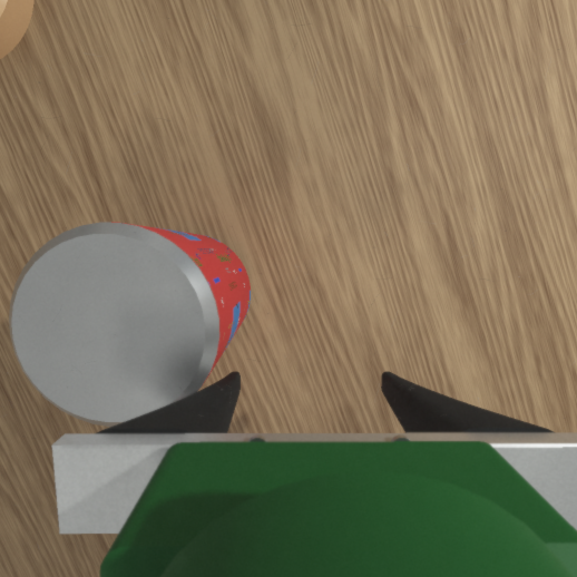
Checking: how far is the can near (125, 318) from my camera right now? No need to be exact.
0.12 m
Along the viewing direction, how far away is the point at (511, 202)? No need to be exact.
0.22 m
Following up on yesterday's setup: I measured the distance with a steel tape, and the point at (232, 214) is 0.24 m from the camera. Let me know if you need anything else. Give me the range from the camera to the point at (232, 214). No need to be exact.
0.24 m
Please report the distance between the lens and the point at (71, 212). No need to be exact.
0.24 m
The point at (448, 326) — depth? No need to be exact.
0.25 m
